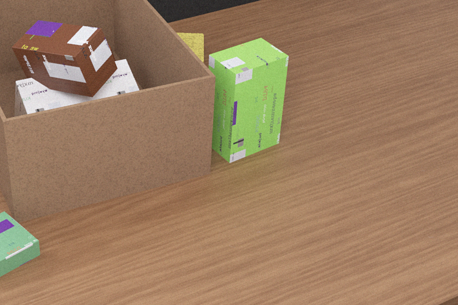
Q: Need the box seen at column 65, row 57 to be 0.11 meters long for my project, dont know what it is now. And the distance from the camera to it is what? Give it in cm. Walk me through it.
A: Physical span ≈ 15.0 cm
Opposite edges: (13, 51), (116, 65)
Apparent span = √((116 - 13)² + (65 - 51)²) = 104 px
Focal length ≈ 880 px
Distance = focal length · physical span / apparent span = 880 · 15.0 / 104 = 126.9 cm
